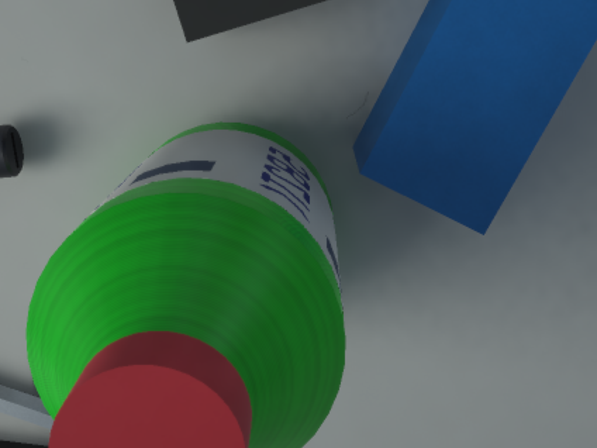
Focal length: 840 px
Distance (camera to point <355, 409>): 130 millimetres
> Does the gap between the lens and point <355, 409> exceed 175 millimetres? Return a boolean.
false
